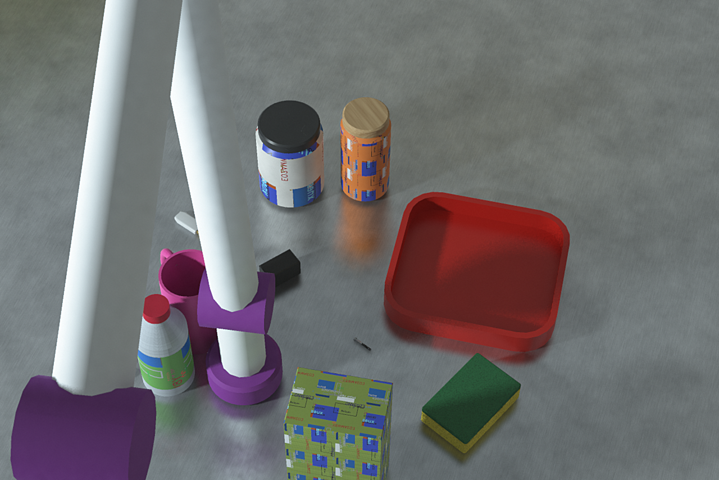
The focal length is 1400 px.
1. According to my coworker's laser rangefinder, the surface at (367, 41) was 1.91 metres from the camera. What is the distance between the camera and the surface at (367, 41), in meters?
1.91 metres
